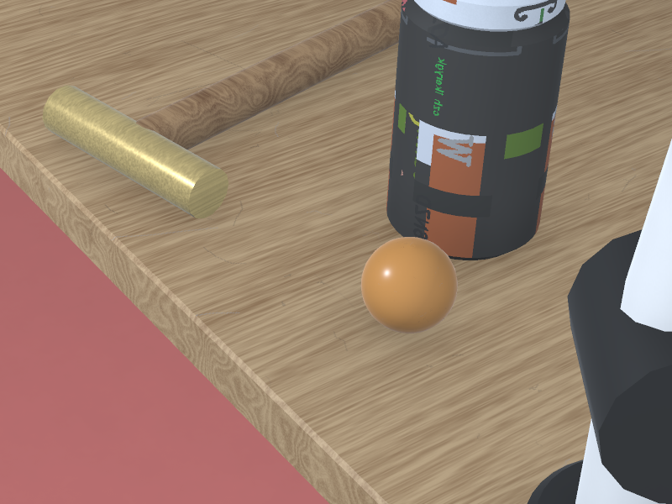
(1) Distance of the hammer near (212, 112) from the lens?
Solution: about 31.3 inches
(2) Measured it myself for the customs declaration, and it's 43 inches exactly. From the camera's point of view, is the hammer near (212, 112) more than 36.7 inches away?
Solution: yes
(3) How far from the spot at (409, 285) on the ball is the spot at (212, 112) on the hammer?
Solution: about 10.1 inches
